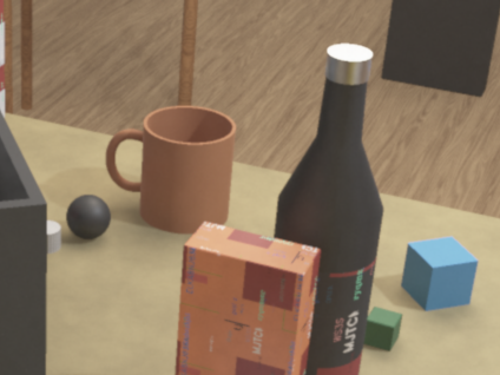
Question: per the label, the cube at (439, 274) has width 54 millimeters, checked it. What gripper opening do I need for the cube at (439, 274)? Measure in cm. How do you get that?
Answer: Physical span = 5.4 cm, as given
So the width is 5.4 cm.
